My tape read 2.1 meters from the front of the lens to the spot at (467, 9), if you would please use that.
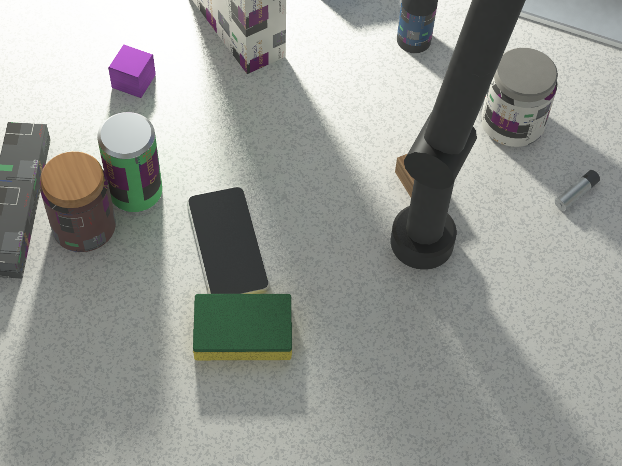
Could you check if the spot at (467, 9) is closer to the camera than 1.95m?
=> No.
